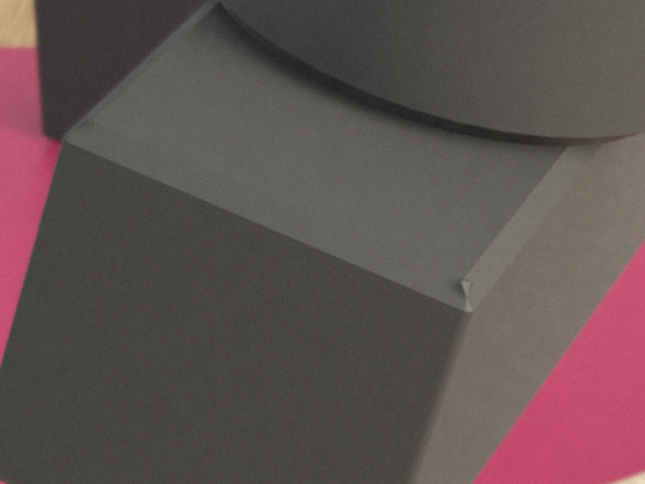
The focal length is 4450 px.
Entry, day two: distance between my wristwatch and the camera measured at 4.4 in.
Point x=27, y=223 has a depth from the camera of 50.9 in.
